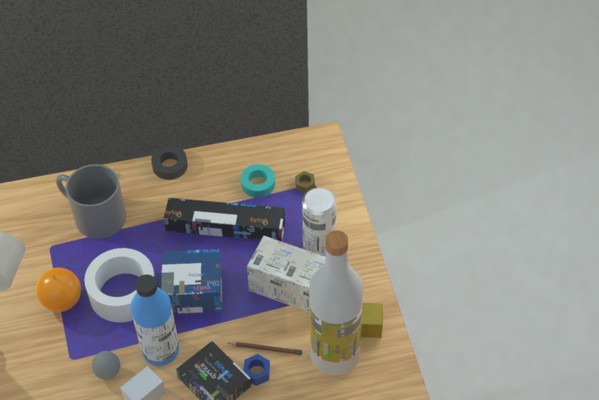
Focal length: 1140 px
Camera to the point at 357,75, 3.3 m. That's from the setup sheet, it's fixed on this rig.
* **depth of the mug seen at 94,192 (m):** 1.9
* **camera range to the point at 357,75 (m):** 3.3
